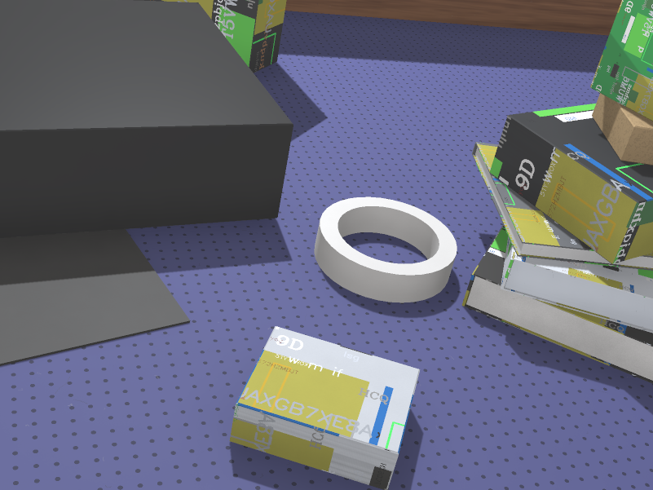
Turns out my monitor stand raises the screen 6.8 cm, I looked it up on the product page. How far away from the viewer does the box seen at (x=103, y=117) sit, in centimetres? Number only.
60

